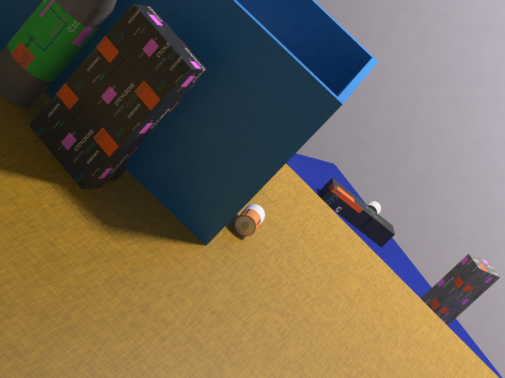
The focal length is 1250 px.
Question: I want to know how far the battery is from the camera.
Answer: 1.44 meters

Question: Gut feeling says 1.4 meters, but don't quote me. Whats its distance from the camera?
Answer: 1.44 meters

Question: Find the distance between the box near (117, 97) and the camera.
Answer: 1.23 meters

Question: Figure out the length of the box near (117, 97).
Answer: 0.18 meters

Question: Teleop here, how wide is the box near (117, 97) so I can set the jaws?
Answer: 0.1 meters

